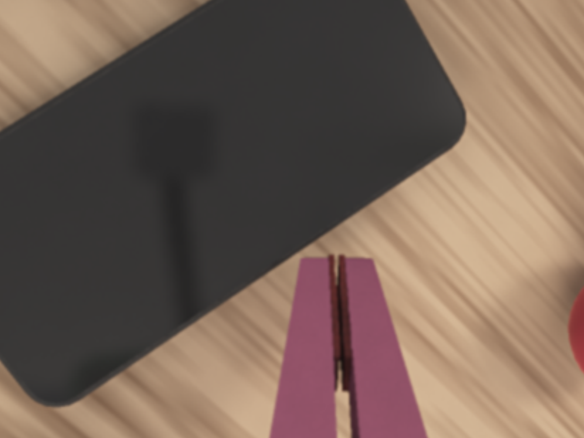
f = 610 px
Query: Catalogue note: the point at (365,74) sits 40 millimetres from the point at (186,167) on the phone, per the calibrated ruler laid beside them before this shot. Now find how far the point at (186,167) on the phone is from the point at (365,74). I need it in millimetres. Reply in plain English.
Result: Straight-line distance, the point at (186,167) on the phone to the point at (365,74): 40 mm.
